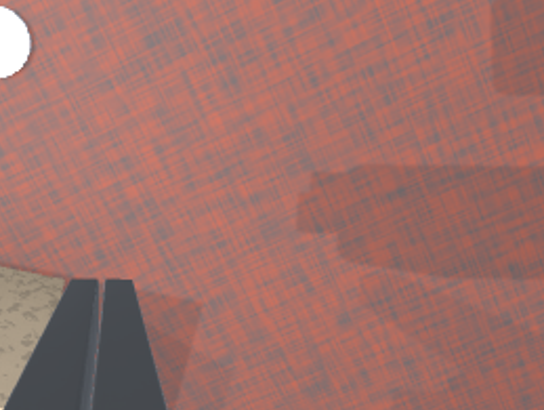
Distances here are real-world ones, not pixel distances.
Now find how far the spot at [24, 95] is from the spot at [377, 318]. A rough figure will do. 6in
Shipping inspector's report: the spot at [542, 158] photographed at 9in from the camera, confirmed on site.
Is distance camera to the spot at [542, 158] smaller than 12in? Yep
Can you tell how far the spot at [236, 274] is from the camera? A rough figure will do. 9in
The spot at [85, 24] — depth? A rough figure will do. 7in
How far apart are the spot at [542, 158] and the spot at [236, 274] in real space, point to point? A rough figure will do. 4in
